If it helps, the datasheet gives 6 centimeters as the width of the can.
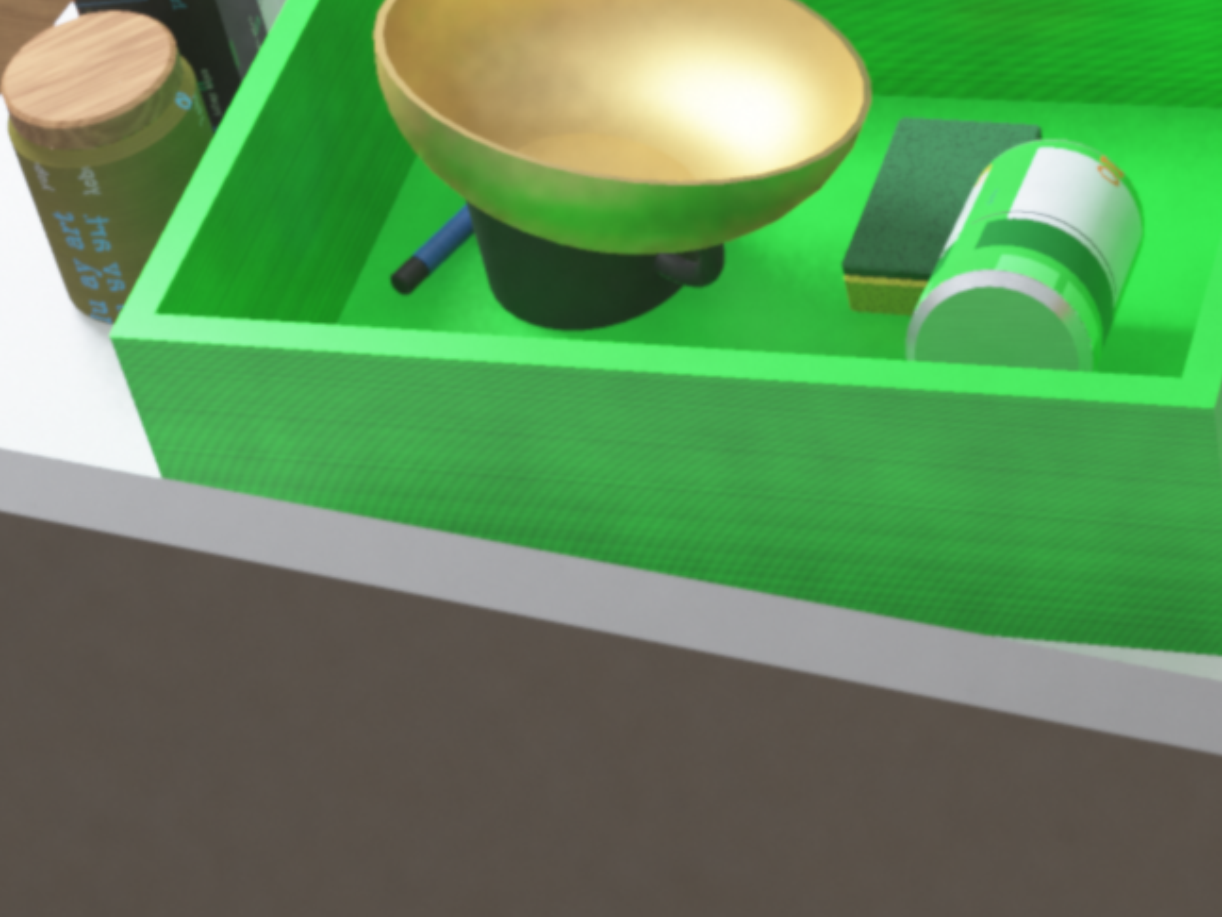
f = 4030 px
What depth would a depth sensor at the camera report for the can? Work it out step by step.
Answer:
Real size = 6.0 cm (your figure)
Edge pixels: (951, 236), (1120, 301)
Size in pixels = √((1120 - 951)² + (301 - 236)²) = 181 px
Distance = focal length · real size / size in pixels = 4030 · 6.0 / 181 = 133.6 cm
